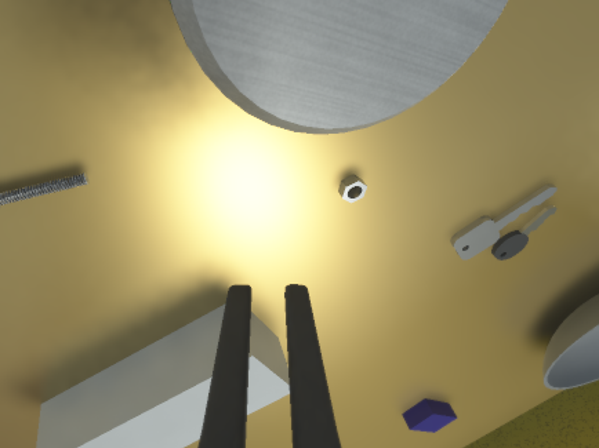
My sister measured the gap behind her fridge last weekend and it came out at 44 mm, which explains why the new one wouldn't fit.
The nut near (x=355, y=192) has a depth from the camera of 182 mm.
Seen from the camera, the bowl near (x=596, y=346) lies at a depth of 385 mm.
